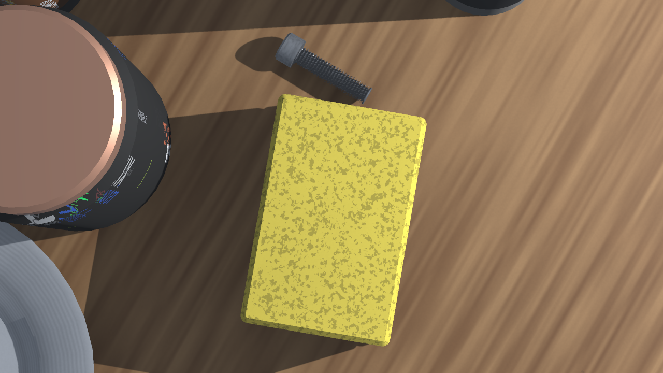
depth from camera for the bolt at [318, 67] ~60.1cm
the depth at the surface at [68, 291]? ~58.9cm
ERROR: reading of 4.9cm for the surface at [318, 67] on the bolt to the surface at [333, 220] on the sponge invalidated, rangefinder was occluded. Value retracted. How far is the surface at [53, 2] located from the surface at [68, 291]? ~11.3cm
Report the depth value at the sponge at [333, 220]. ~56.6cm
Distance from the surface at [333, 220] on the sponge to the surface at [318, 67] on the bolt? ~7cm
